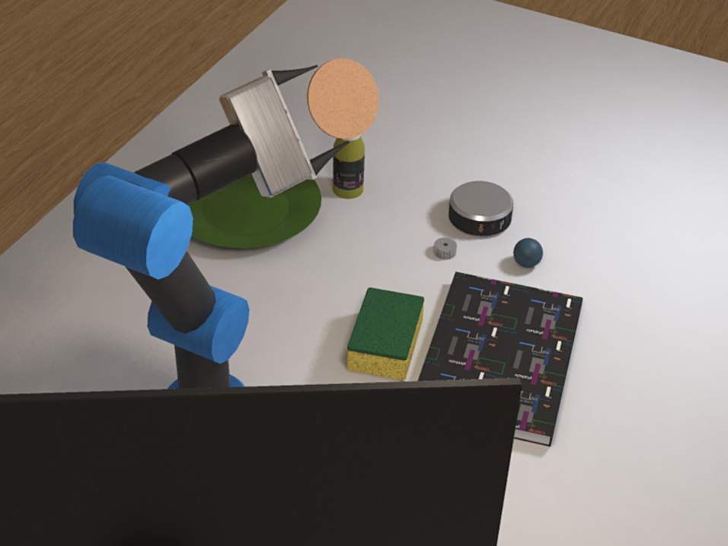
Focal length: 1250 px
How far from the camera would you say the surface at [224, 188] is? About 5.6 ft.
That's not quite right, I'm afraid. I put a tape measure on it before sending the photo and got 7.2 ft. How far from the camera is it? The depth is 7.2 ft.
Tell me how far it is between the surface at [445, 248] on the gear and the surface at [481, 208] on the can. 0.3 ft
